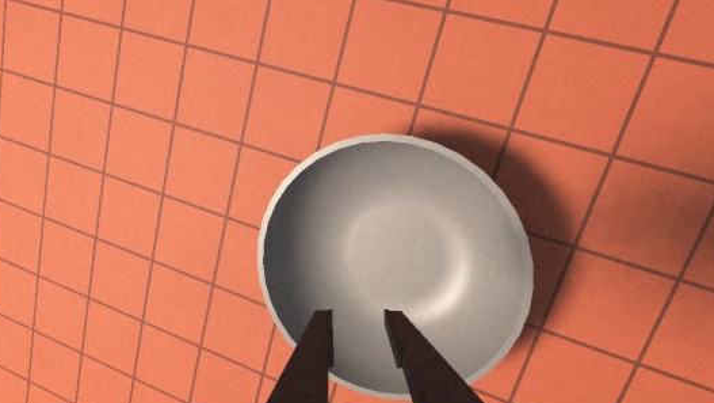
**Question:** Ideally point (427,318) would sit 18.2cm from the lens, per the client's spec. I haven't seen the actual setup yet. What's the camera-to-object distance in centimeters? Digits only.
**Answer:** 23

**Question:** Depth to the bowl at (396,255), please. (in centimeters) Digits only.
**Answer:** 23

